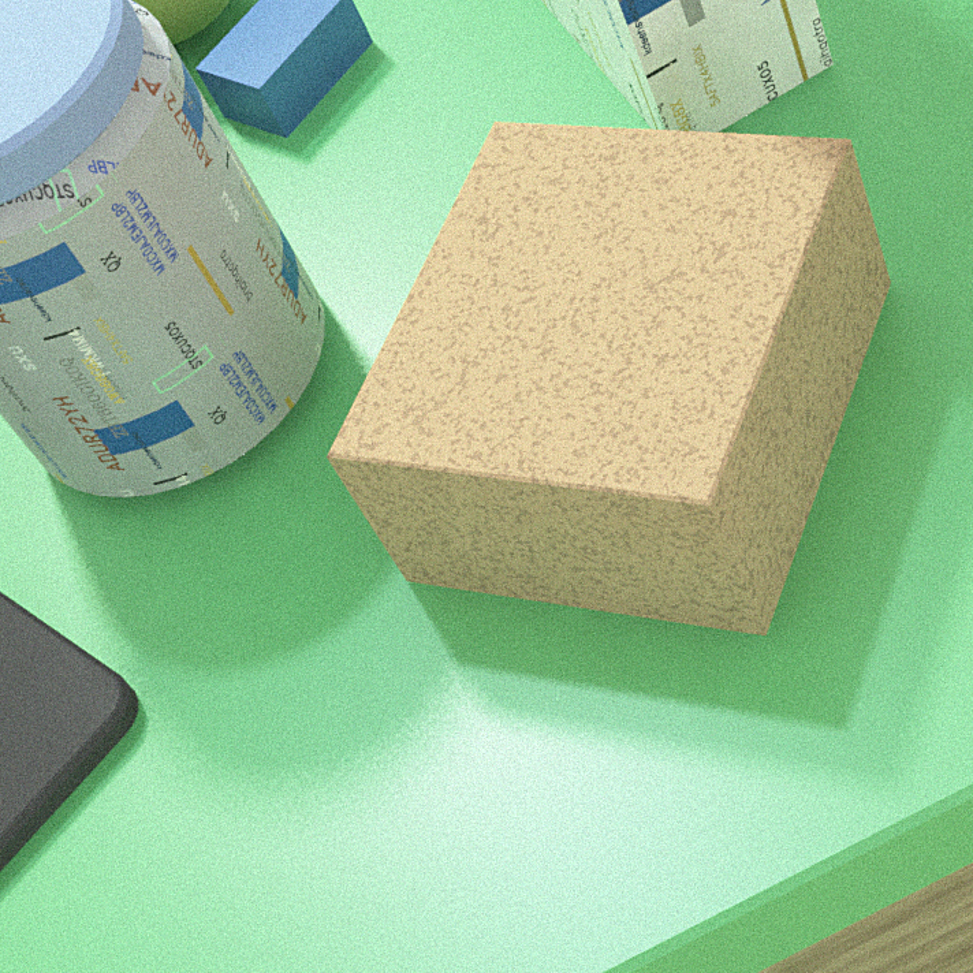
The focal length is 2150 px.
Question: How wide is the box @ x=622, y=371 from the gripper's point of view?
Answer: 10.8 centimeters

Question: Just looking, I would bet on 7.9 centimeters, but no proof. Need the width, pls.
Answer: 10.8 centimeters

